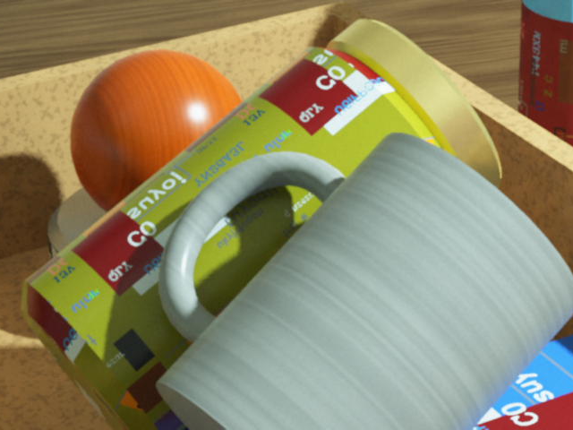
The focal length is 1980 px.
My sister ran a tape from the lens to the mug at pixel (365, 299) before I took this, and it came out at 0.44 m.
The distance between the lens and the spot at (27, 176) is 0.683 m.
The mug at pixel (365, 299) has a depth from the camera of 0.44 m.
